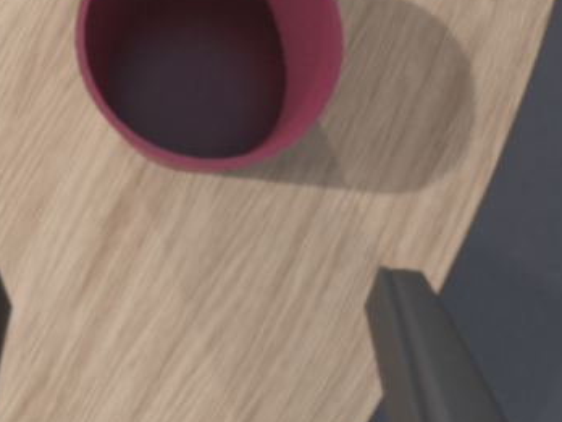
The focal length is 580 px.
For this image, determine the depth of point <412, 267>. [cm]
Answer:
About 29.3 centimetres from the camera.
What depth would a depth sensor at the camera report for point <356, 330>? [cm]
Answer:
Maybe 28.9 centimetres.
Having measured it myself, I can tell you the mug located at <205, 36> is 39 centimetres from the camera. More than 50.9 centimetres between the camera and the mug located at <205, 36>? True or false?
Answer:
false
